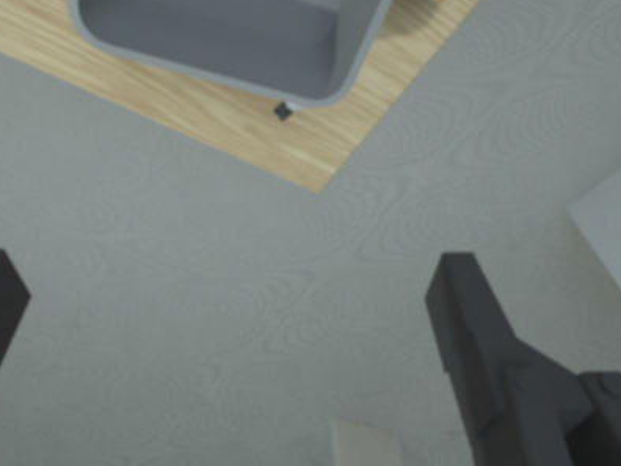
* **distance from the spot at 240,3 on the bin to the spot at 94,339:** 196.8 cm.
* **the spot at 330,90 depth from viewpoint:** 29.9 cm.
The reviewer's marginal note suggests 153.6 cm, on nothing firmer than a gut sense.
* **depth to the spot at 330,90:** 29.9 cm.
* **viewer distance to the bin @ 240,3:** 32.5 cm.
